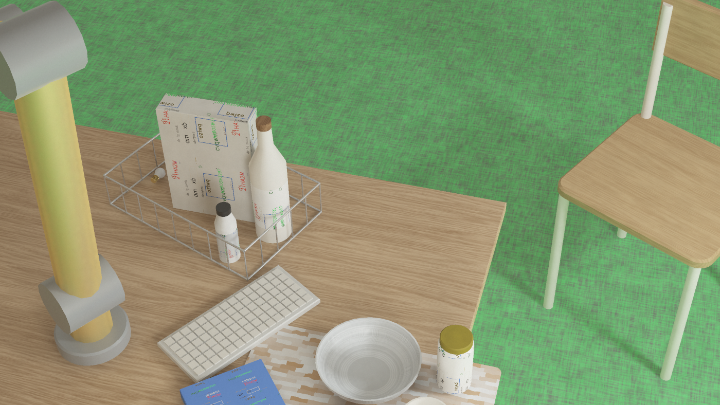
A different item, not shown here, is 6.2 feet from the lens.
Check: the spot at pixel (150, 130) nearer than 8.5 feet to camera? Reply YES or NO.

NO

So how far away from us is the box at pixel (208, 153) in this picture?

7.5 feet

